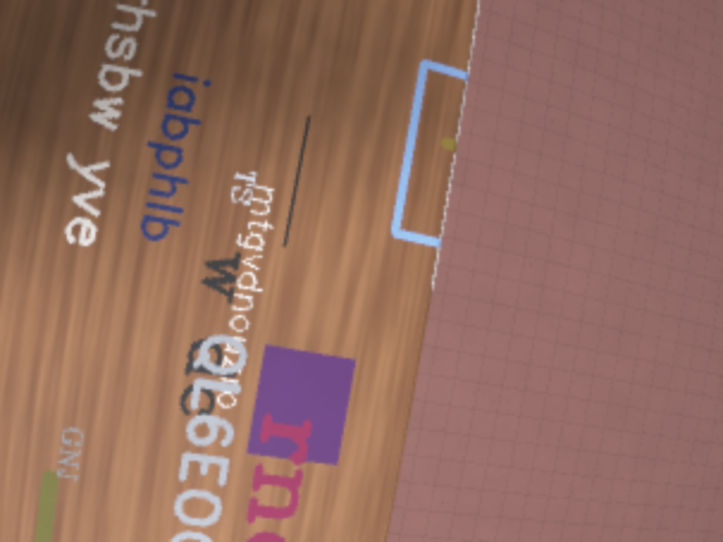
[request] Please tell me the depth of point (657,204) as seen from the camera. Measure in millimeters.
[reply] 1265
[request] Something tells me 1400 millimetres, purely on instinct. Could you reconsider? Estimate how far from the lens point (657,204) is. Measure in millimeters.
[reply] 1265
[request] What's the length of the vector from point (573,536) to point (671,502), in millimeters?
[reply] 194
